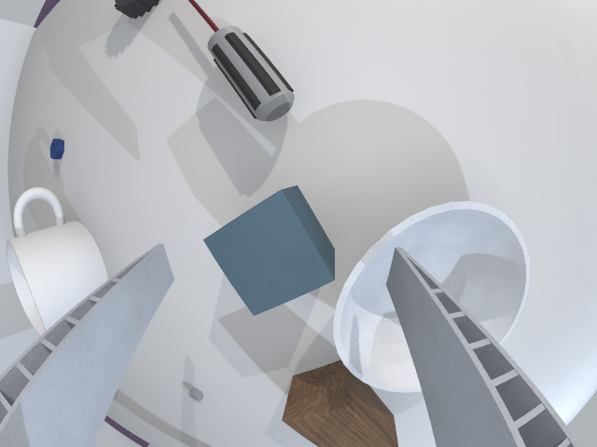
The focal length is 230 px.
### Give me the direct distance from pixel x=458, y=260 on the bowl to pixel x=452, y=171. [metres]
0.048 metres.

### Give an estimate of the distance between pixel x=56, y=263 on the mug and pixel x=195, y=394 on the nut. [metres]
0.162 metres.

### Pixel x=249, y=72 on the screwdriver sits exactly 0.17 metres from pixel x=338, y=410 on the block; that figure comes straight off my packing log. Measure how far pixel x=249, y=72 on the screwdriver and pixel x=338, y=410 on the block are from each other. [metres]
0.17 metres.

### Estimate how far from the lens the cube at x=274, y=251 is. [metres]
0.083 metres.

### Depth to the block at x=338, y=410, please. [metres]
0.093 metres.

